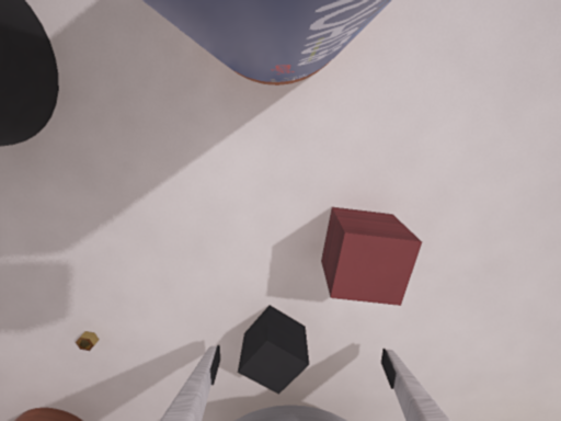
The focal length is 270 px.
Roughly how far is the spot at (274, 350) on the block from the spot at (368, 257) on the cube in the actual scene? Somewhere around 2.6 inches.
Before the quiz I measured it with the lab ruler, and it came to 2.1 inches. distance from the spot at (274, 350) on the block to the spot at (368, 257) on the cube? Straight line: 2.1 inches.
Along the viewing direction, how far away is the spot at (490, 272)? That's 4.6 inches.
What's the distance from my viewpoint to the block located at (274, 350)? 4.2 inches.
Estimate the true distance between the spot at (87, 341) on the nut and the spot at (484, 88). Straight line: 7.8 inches.
